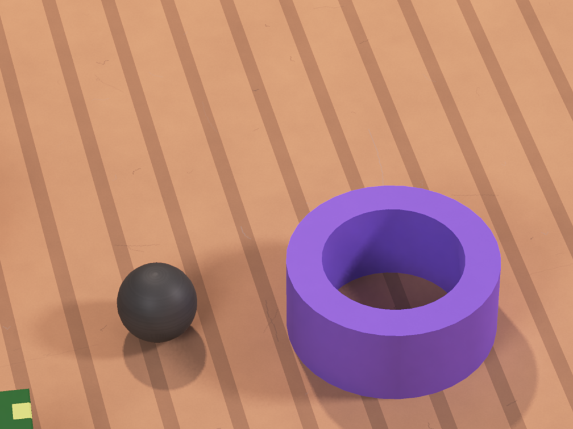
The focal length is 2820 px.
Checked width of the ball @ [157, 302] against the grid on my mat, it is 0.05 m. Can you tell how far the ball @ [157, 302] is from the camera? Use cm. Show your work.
Real size ≈ 5.0 cm (as stated)
Opposite edges: (121, 320), (192, 284)
Size in the image = √((192 − 121)² + (320 − 284)²) = 80 px
Distance from the camera = focal length × real size / size in the image = 2820 × 5.0 / 80 = 176.2 cm
